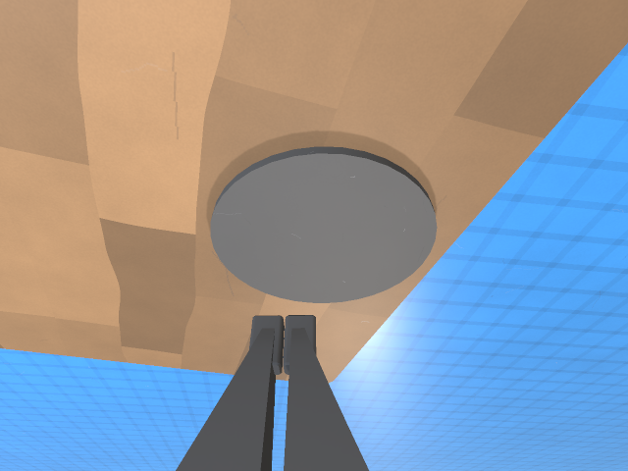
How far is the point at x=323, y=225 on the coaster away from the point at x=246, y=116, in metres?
0.054
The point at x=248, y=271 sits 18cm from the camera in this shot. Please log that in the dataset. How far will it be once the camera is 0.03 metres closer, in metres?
0.15
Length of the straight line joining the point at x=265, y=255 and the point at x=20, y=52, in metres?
0.106
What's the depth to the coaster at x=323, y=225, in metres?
0.156
